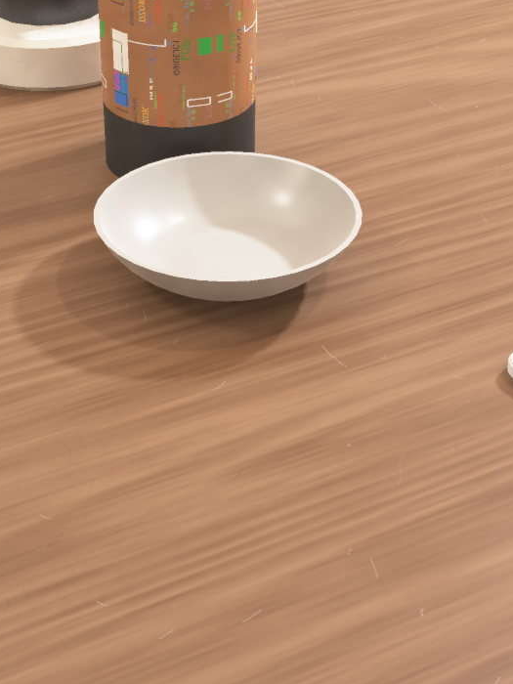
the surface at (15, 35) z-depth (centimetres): 93.6
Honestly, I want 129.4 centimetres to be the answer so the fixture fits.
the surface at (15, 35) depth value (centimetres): 93.6
